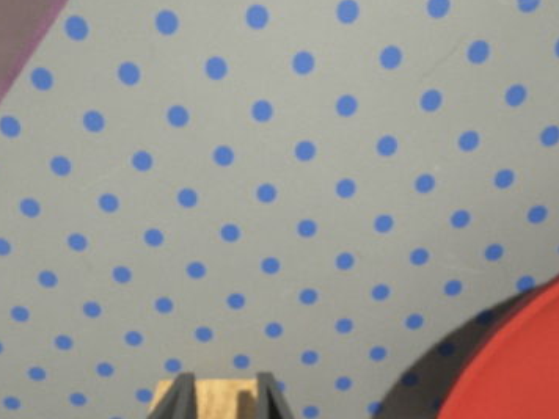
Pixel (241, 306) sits 12.7 cm from the camera.
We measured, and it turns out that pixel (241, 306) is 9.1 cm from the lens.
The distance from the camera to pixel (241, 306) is 9.1 cm.
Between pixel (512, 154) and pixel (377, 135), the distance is 2.8 cm.
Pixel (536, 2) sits 7.8 cm from the camera.
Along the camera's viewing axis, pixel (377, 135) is 8.2 cm out.
